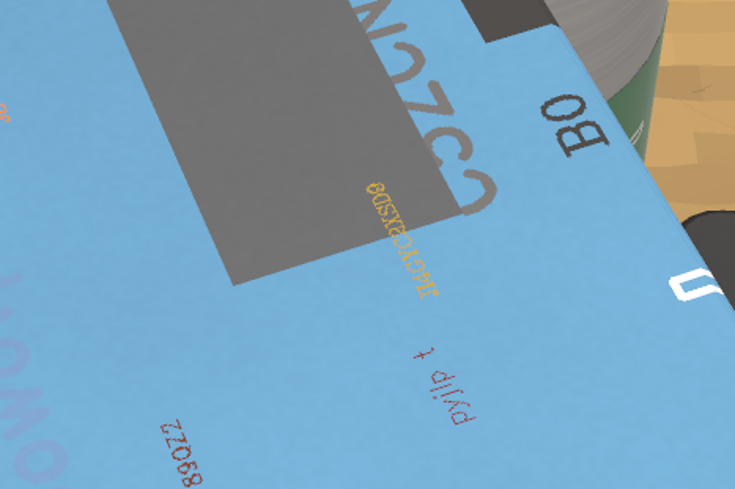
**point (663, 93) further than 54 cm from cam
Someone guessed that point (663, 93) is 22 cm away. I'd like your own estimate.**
No.

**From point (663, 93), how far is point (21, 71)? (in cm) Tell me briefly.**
Just about 30 cm.

